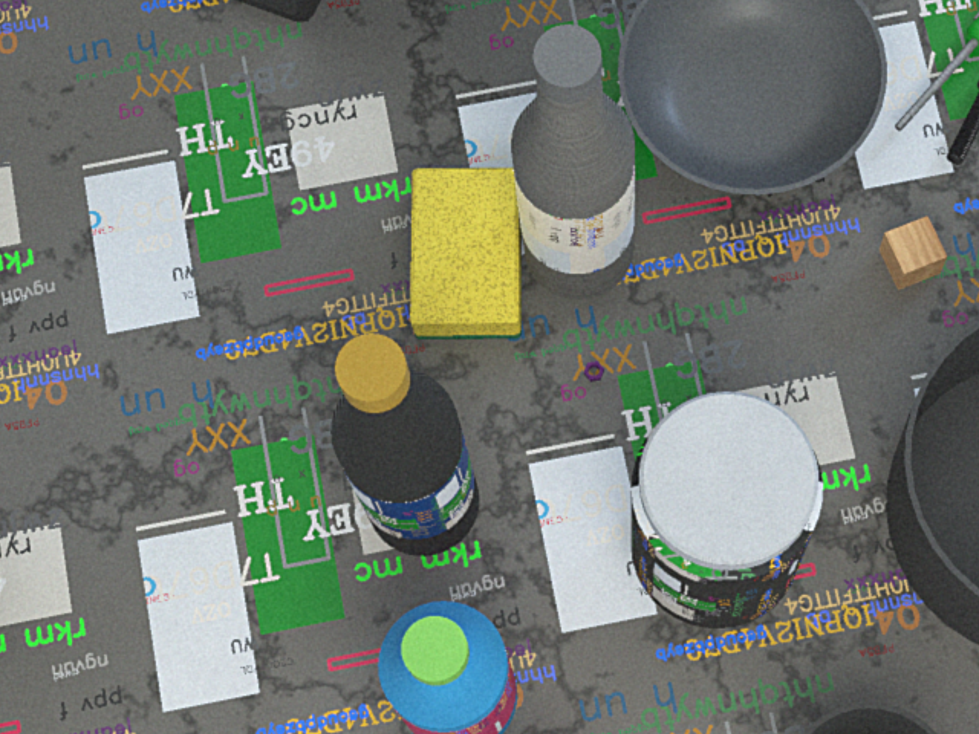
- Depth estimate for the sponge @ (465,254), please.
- 108.8 centimetres.
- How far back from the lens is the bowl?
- 114 centimetres.
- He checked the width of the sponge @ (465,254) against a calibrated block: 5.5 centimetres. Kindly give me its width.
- 5.5 centimetres.
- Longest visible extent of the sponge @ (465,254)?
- 8.8 centimetres.
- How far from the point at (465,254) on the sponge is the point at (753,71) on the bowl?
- 18.8 centimetres.
